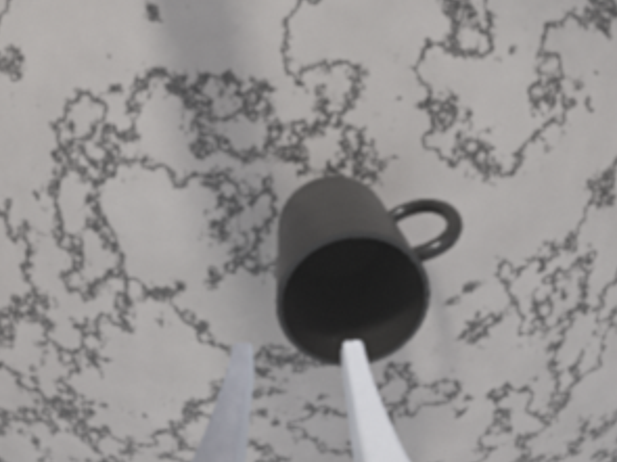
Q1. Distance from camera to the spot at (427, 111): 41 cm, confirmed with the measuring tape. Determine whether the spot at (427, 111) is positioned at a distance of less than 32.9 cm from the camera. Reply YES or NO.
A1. NO

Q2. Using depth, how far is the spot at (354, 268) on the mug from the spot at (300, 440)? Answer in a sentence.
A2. The direct distance between the spot at (354, 268) on the mug and the spot at (300, 440) works out to 26.1 cm.

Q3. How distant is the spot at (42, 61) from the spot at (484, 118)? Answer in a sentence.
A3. The Euclidean distance from the spot at (484, 118) to the spot at (42, 61) measures 43.5 cm.

